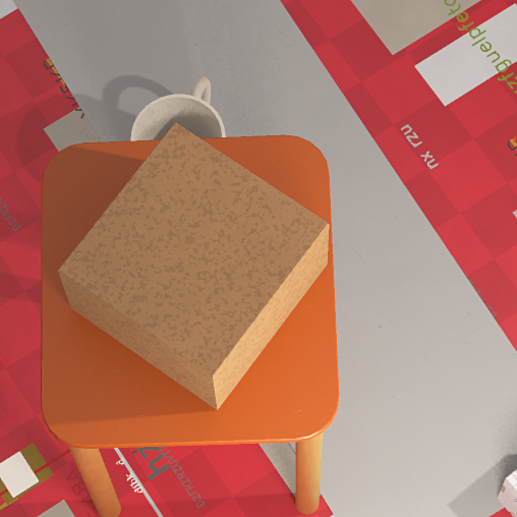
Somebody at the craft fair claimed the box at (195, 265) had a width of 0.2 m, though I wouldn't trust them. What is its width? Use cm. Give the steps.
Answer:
Depth ≈ 139.4 cm
Edges: (113, 200), (280, 326)
Span in pixels = √((280 − 113)² + (326 − 200)²) = 209 px
Focal length ≈ 1950 px
Real span = depth × span in pixels ÷ focal length = 139.4 × 209 ÷ 1950 = 14.9 cm
